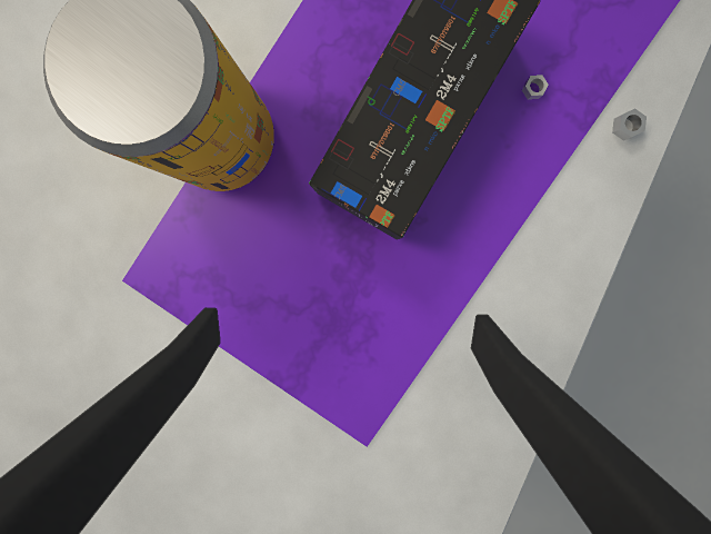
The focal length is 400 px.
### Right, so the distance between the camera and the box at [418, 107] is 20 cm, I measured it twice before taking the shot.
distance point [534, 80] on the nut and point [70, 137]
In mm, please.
Roughly 284 mm

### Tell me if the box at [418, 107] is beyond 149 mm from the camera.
Yes

